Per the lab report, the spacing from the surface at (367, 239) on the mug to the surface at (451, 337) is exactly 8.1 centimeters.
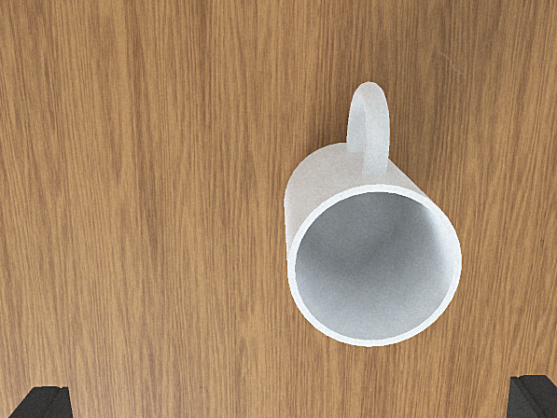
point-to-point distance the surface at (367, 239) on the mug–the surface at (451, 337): 8.1 centimeters
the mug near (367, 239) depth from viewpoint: 30.1 centimeters
